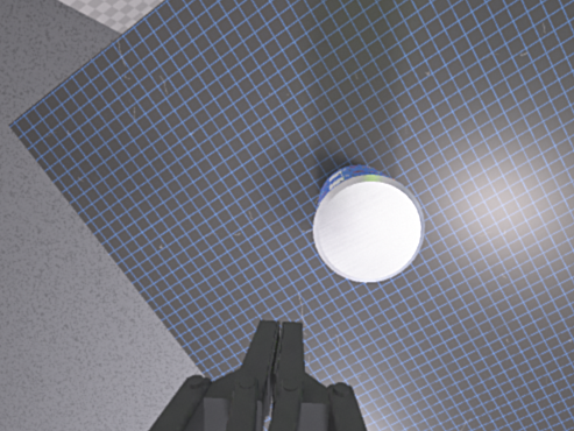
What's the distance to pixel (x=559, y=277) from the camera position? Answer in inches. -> 12.5
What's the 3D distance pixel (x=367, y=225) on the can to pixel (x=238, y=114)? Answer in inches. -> 6.9
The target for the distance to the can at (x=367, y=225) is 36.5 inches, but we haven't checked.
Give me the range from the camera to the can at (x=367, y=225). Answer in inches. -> 8.7
